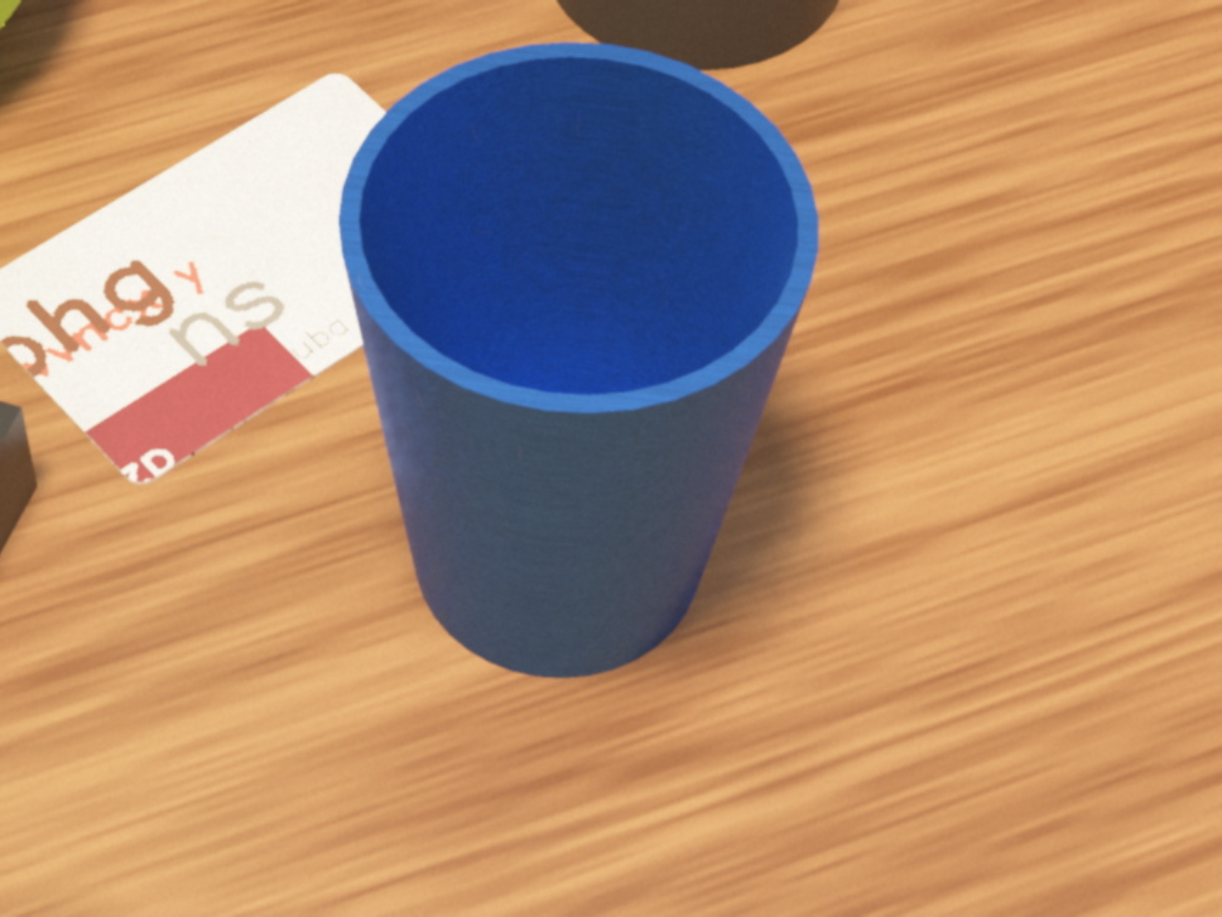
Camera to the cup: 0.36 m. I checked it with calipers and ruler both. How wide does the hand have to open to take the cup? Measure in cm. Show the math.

Depth ≈ 36.0 cm (your figure)
Endpoints: (375, 402), (802, 303)
Size in the image = √((802 - 375)² + (402 - 303)²) = 438 px
Focal length ≈ 2860 px
Physical size = depth × size in the image / focal length = 36.0 × 438 / 2860 = 5.5 cm
